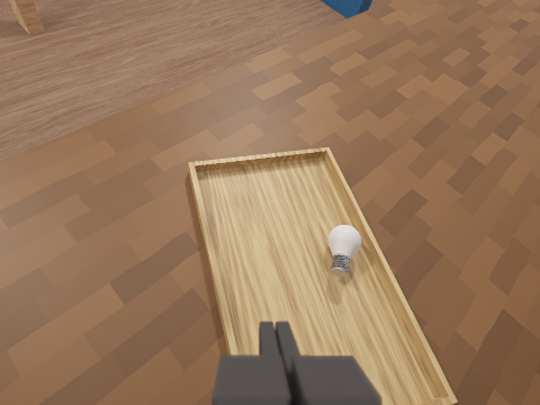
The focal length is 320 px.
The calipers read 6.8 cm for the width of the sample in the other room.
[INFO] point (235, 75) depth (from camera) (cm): 38.5
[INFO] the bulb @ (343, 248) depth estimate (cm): 25.9
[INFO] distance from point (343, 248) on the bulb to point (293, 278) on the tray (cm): 4.8
